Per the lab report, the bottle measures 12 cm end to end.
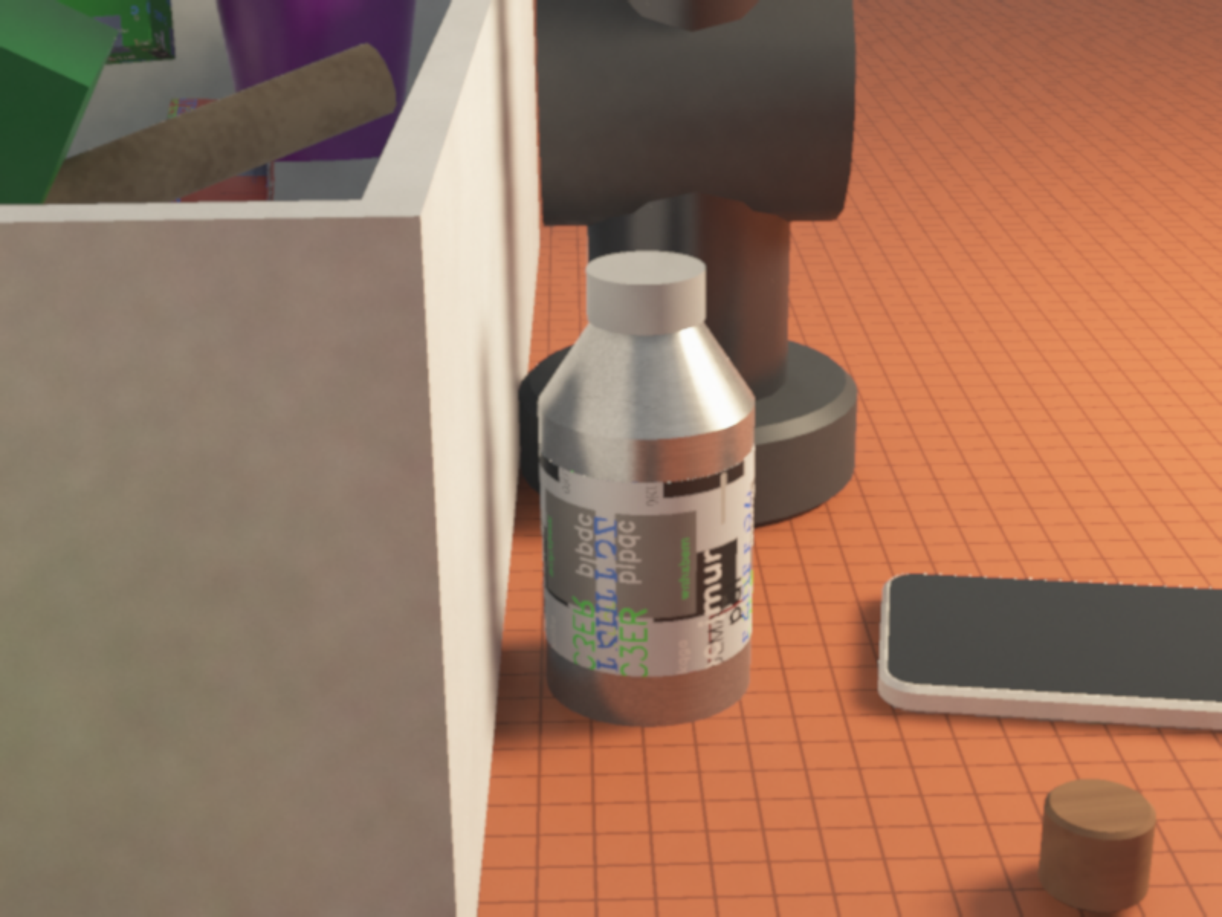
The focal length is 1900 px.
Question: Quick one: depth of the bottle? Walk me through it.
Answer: Real span ≈ 12.0 cm (given)
Edge pixels: (646, 252), (646, 726)
Span in the image = 726 − 252 = 474 px
Distance = focal length × real span ÷ span in the image = 1900 × 12.0 ÷ 474 = 48.1 cm
